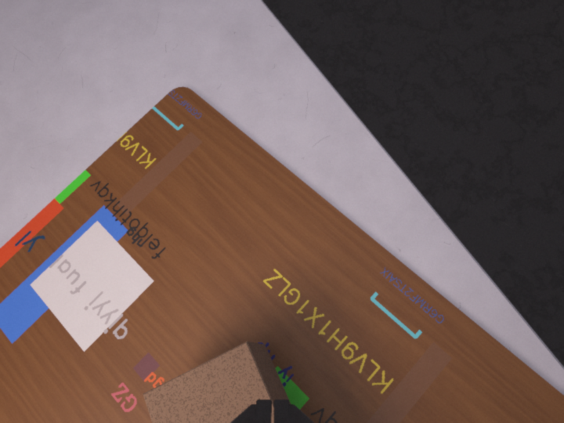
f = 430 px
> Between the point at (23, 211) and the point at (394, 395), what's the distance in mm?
Looks like 358 millimetres.
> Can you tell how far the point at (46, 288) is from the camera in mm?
The point at (46, 288) sits about 368 millimetres away.
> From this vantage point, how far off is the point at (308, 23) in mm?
Roughly 1231 millimetres.
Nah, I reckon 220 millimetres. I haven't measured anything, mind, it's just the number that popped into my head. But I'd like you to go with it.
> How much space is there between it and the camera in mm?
1231 millimetres or so.
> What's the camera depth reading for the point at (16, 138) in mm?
The depth is 426 millimetres.
